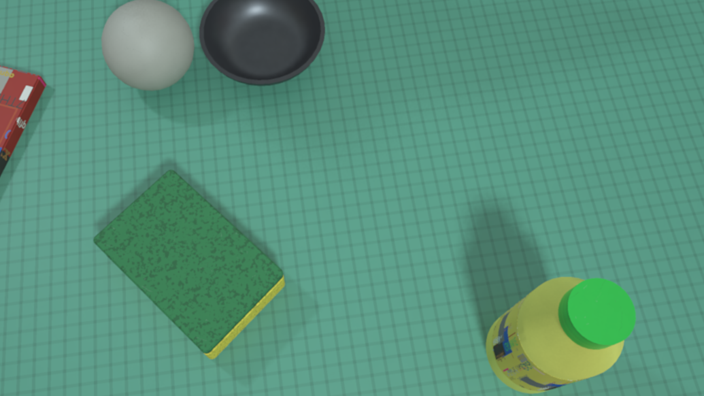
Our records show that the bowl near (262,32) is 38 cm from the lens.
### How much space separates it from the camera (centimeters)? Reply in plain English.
I'll go with the given 38 cm.

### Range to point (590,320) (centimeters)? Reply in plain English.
24 cm.

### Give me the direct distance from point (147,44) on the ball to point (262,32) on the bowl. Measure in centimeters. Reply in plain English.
It comes to 7.5 cm.

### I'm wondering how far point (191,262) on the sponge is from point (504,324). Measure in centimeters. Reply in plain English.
I get 14.3 cm.

